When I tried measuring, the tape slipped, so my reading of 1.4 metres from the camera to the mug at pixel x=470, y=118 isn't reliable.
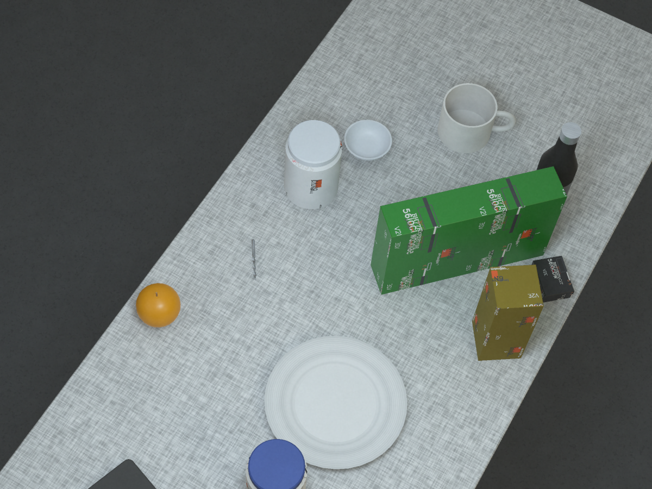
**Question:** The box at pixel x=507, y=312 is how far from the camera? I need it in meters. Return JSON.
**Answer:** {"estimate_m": 1.83}

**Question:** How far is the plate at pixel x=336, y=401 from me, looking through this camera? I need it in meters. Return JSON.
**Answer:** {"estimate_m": 1.93}

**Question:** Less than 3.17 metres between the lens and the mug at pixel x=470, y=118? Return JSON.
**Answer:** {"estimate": true}

